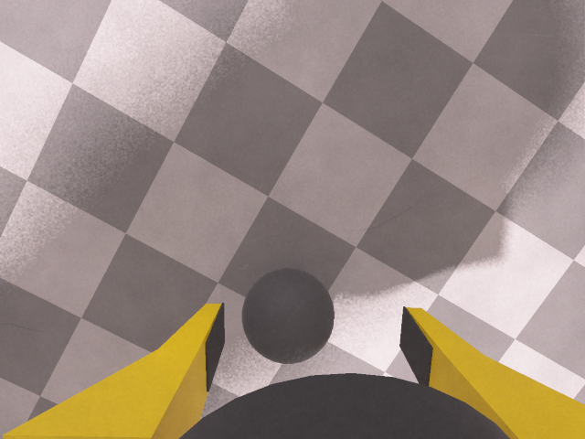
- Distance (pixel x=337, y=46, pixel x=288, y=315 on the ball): 11.5 cm
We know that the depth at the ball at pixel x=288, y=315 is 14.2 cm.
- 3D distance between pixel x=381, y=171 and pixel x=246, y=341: 10.5 cm
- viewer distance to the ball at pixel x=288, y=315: 14.2 cm
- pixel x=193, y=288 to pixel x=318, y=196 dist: 7.4 cm
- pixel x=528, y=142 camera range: 17.1 cm
